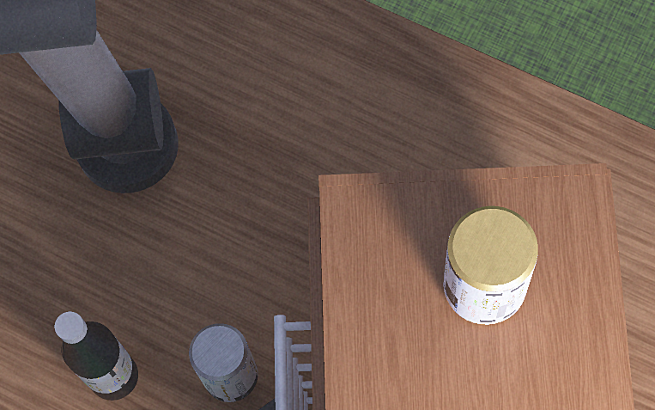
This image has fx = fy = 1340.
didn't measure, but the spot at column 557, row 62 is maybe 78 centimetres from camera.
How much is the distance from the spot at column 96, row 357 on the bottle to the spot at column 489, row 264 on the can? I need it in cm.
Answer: The vector from the spot at column 96, row 357 on the bottle to the spot at column 489, row 264 on the can has a length of 54.6 centimetres.
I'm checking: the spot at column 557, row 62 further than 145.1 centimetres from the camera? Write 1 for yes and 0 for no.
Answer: 1
